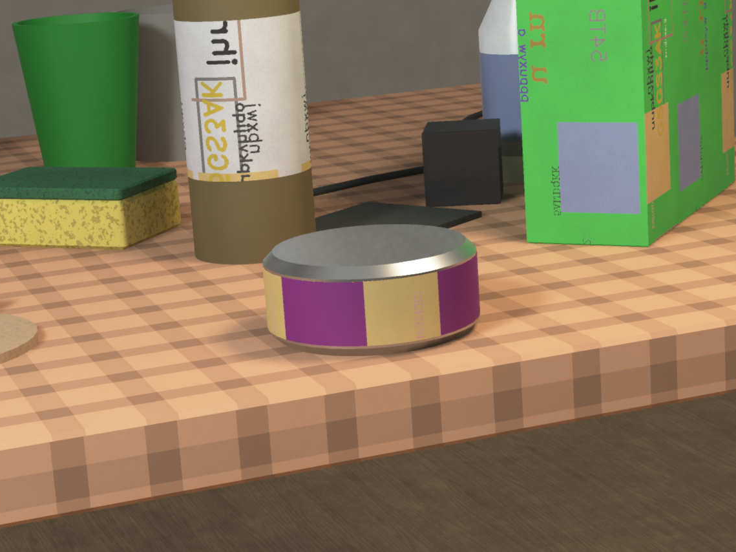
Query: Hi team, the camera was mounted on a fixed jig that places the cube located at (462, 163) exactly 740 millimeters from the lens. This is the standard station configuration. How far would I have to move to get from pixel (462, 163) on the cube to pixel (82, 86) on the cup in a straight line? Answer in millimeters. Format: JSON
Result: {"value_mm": 199}
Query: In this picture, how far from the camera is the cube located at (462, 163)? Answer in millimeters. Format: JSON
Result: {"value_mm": 740}
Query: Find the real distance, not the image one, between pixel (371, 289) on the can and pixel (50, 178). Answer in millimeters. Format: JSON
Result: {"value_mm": 249}
